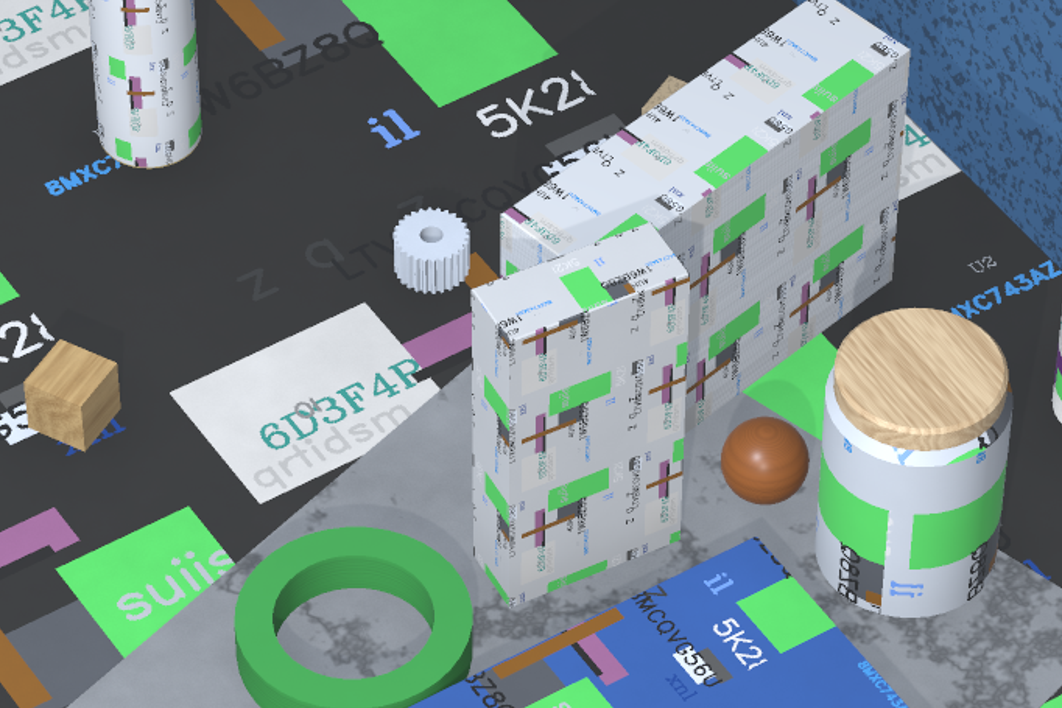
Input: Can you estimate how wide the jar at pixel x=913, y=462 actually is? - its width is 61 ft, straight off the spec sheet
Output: I think there's been a mix-up: it looks like 0.3 ft, not 61 ft.
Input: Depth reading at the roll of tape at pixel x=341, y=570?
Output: 8 ft.
